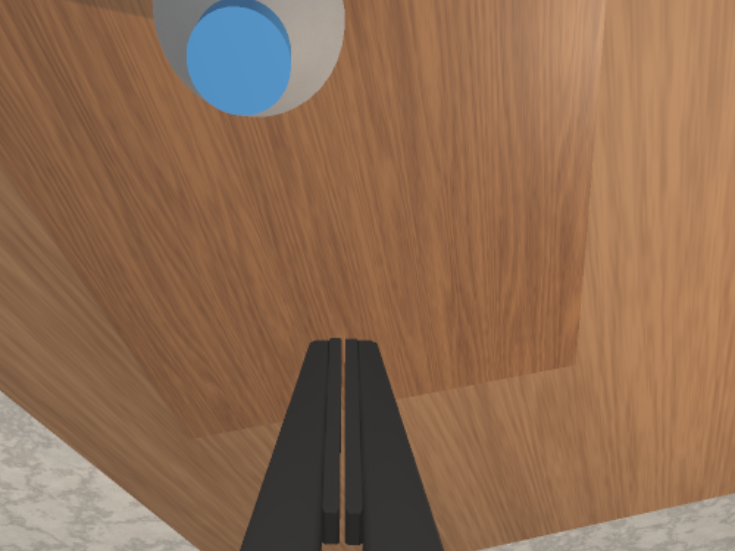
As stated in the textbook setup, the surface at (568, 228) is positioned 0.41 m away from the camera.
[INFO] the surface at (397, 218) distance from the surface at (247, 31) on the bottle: 0.244 m
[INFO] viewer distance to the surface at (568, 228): 0.41 m
